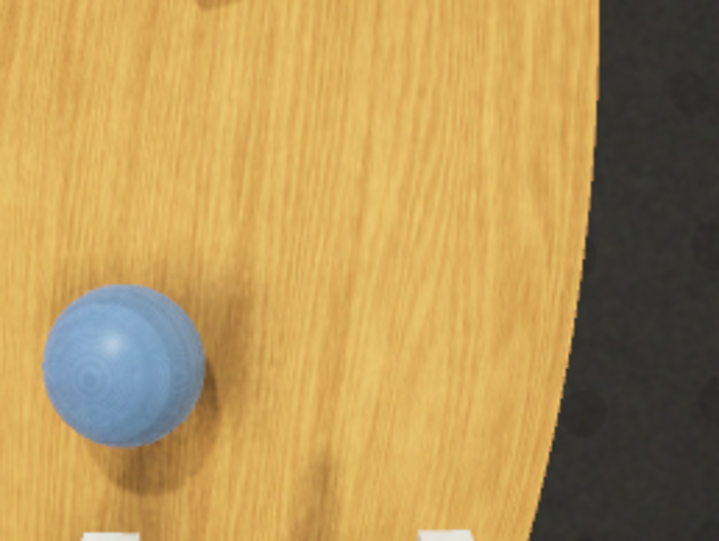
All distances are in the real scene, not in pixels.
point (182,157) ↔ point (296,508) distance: 10.9 cm
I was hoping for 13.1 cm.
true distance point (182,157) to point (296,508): 10.9 cm
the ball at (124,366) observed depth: 14.9 cm
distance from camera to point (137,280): 19.2 cm
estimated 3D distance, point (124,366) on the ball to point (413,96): 10.8 cm
